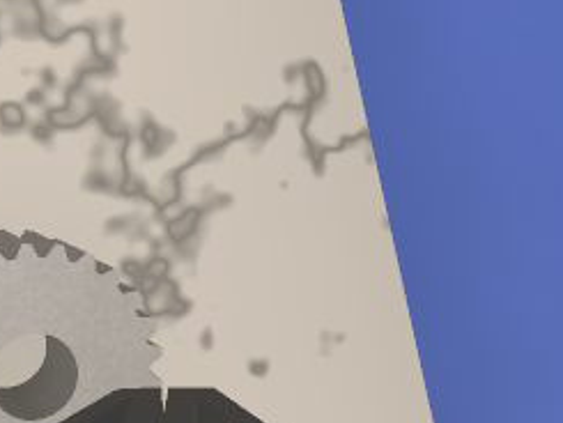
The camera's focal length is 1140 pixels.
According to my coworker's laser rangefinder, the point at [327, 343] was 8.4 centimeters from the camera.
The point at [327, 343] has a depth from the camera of 8.4 centimeters.
